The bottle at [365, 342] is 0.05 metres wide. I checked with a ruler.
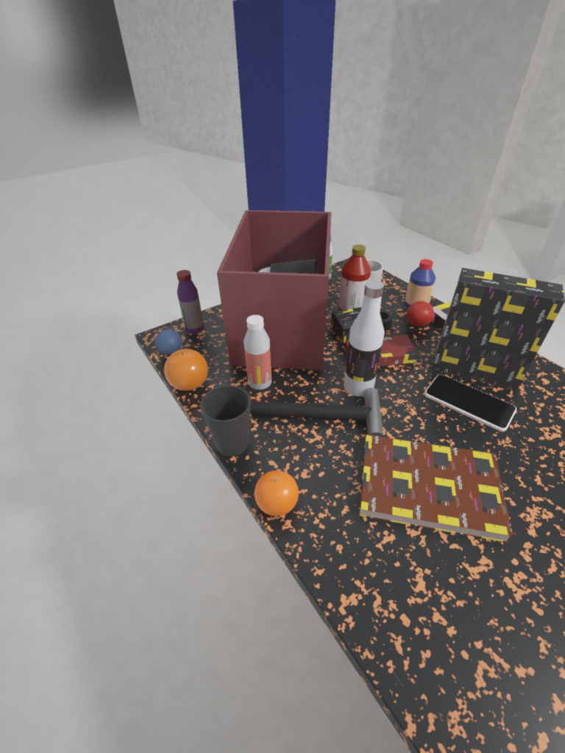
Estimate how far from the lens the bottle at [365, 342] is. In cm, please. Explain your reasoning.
Actual span ≈ 5.0 cm (as stated)
Edges: (349, 336), (383, 340)
Span in pixels = √((383 - 349)² + (340 - 336)²) = 34 px
Focal length ≈ 400 px
Depth = focal length · actual span / span in pixels = 400 · 5.0 / 34 = 58.8 cm
